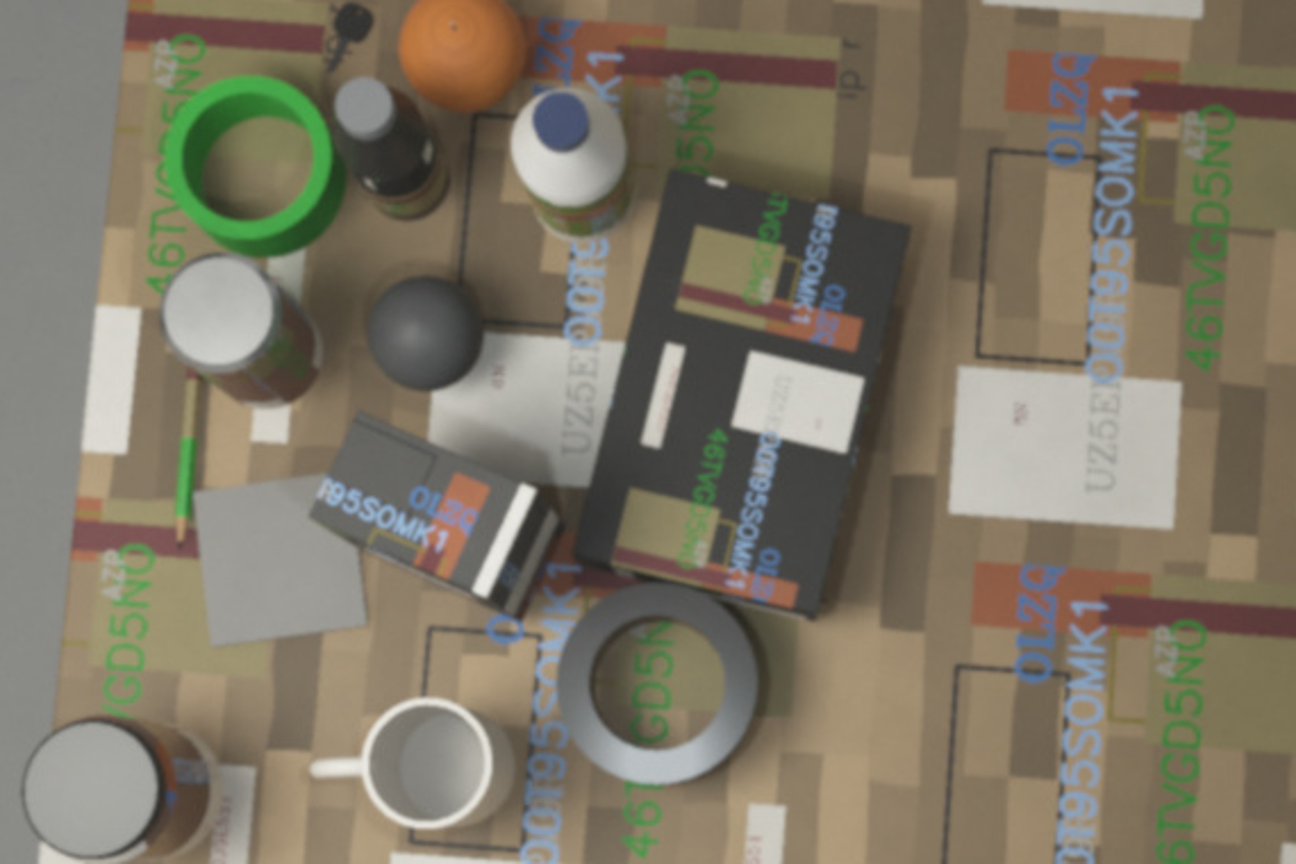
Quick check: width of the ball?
0.06 m

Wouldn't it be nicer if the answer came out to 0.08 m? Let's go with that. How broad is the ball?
0.06 m

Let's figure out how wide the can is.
0.06 m

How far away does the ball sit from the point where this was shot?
1.3 m

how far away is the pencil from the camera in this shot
1.35 m

